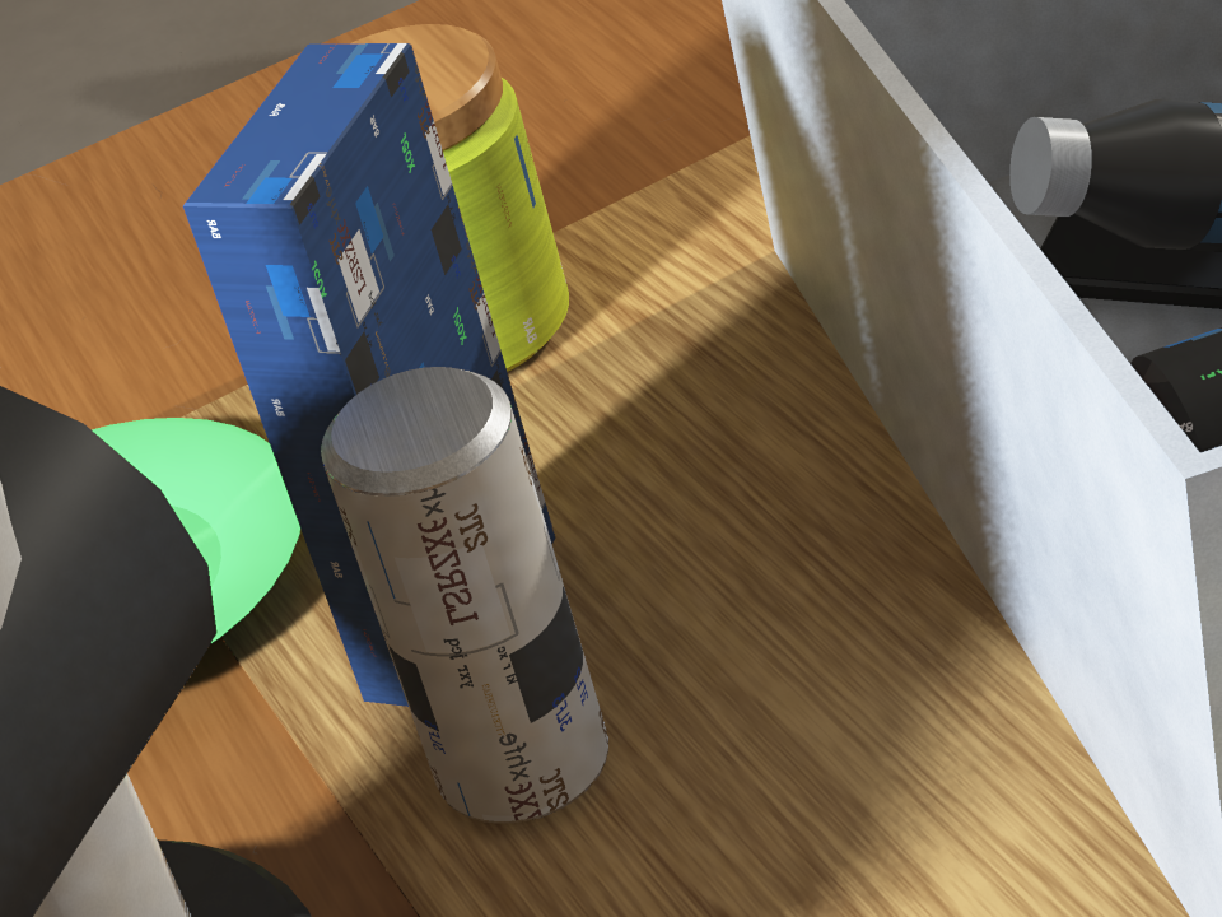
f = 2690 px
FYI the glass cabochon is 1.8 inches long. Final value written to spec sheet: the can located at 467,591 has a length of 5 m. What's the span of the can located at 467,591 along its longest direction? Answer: 5 m can't be right. It looks like about 5 inches.
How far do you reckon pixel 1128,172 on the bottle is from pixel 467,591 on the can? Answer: roughly 10 inches
